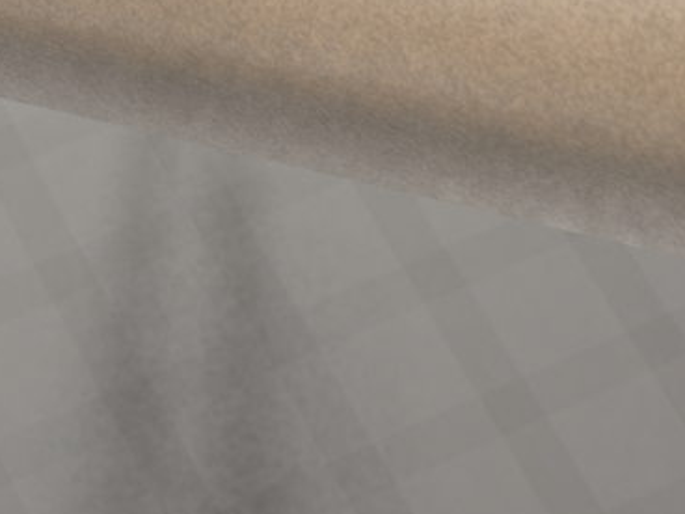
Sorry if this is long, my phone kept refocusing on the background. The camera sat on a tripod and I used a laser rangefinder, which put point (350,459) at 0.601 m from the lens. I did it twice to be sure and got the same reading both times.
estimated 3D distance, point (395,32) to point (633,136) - 0.022 m
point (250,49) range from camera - 0.224 m
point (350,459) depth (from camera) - 0.601 m
